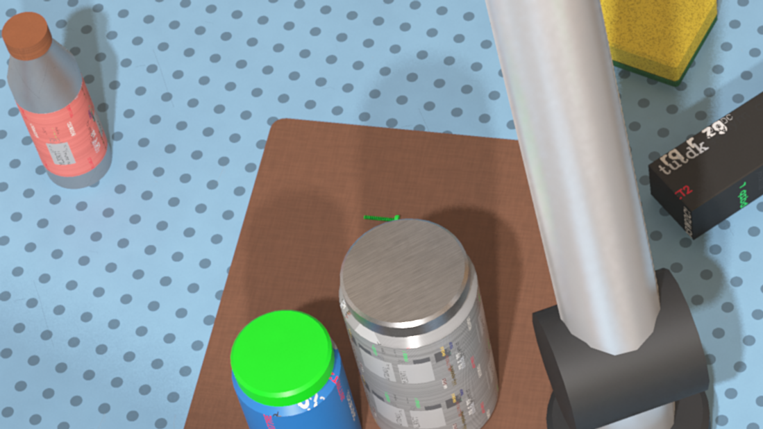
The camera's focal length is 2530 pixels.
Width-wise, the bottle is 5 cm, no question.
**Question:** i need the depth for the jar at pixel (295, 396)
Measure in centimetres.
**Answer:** About 163 cm

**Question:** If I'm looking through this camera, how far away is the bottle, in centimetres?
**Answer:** About 181 cm

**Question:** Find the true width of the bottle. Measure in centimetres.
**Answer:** 5 cm

